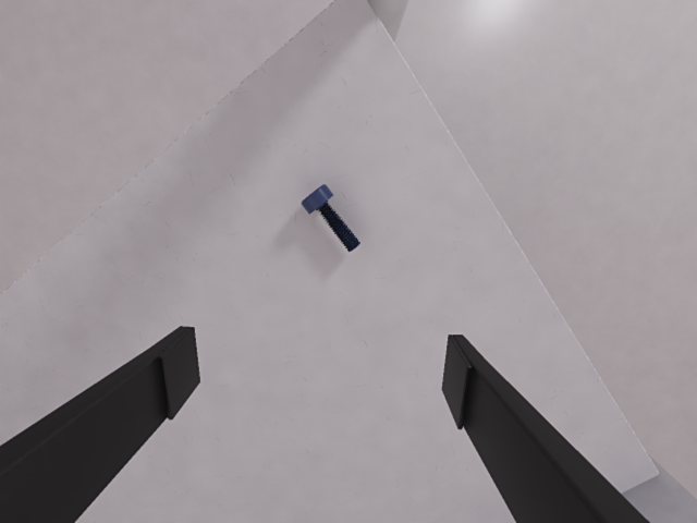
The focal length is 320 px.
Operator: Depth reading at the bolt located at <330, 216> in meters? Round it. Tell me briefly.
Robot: The camera is 0.38 metres from the bolt located at <330, 216>.
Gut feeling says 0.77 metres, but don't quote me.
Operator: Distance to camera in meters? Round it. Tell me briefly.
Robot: Roughly 0.38 metres from the viewpoint.
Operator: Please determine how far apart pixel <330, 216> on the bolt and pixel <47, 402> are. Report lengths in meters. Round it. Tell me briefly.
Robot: Approximately 0.51 metres.
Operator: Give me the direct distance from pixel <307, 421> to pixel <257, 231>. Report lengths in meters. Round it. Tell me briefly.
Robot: My estimate is 0.3 metres.
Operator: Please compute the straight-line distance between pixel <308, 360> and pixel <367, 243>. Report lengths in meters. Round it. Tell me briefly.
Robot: ~0.19 metres
